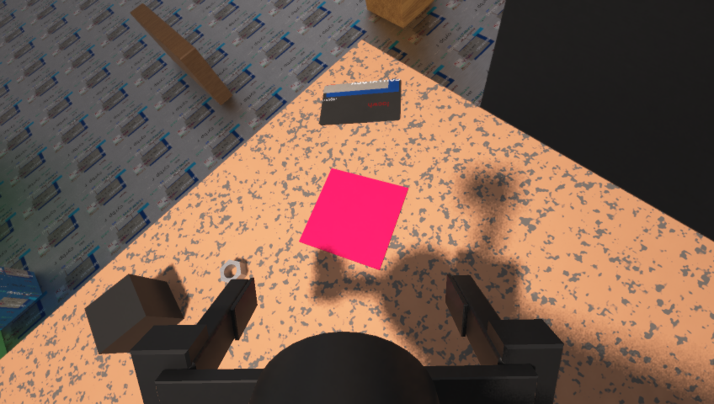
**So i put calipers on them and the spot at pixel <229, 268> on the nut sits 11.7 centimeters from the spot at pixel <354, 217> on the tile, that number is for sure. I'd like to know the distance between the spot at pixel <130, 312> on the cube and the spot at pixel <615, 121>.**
approximately 75.9 centimeters

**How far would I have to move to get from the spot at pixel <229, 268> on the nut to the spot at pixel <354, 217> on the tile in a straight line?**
11.7 centimeters

